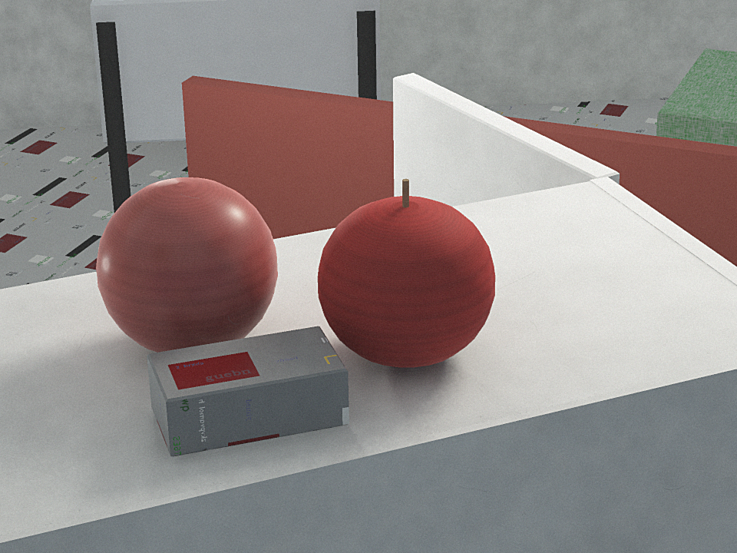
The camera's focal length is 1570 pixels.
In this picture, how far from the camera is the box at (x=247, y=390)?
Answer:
526 mm
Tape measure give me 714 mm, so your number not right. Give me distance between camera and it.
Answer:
714 mm
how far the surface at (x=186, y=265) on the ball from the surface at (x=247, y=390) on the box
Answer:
72 mm
